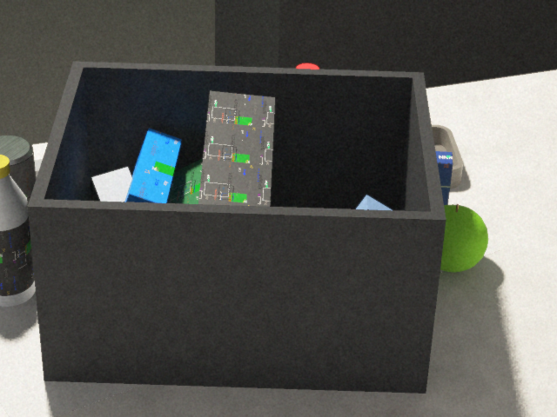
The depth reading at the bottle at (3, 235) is 146 cm.
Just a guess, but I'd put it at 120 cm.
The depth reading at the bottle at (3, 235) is 146 cm.
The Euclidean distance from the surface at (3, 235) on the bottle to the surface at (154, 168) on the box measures 18 cm.
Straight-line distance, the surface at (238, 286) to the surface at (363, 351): 15 cm.
